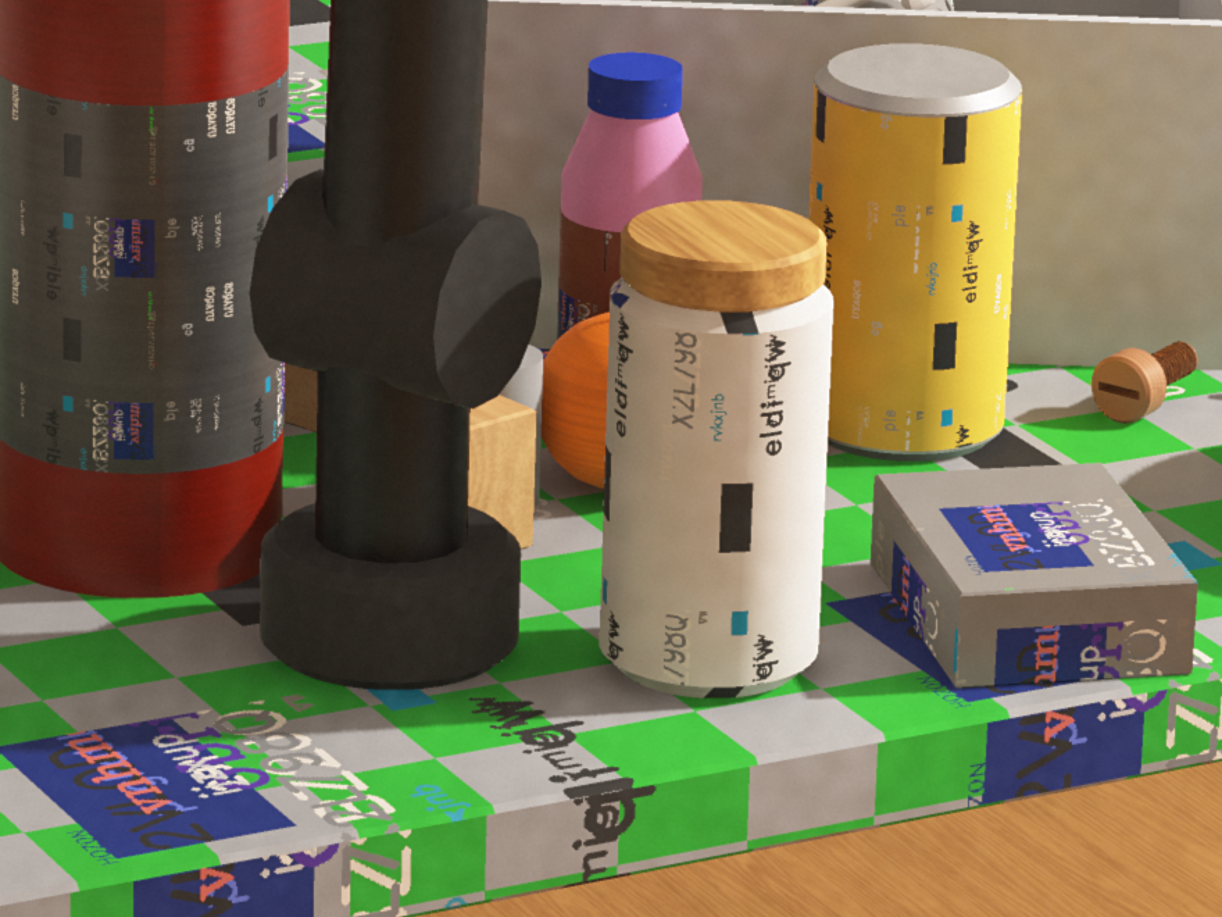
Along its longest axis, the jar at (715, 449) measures 0.14 m.
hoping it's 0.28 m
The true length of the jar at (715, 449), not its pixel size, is 0.14 m.
